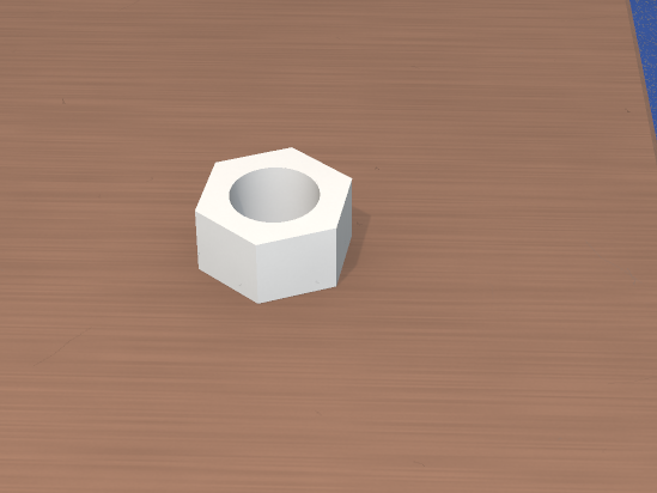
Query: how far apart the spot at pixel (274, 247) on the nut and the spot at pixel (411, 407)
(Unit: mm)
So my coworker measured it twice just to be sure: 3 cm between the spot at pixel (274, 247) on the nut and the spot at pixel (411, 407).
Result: 30
